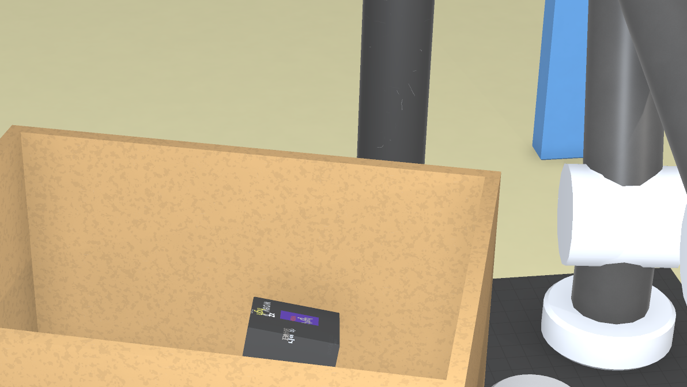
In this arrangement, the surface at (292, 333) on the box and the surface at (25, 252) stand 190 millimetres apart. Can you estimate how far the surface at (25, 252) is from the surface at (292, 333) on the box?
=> It's 190 millimetres.
